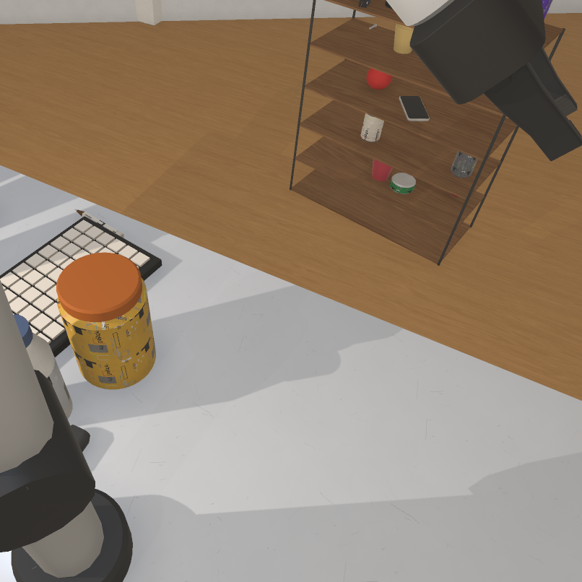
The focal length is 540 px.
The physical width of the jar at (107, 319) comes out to 3 in.
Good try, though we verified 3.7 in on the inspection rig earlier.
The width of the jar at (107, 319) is 3.7 in.
